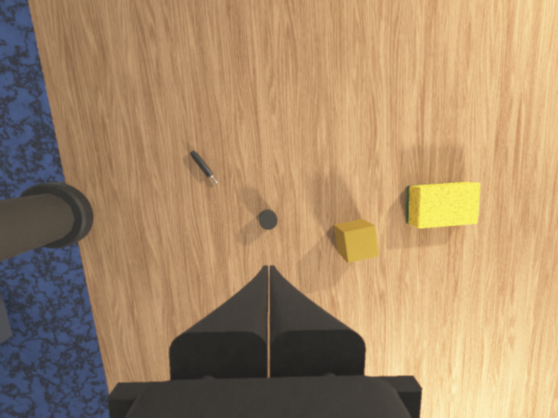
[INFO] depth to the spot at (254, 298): 4.1 inches.
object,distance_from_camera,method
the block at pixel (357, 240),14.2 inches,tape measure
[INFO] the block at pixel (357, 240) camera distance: 14.2 inches.
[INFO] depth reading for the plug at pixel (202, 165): 14.2 inches.
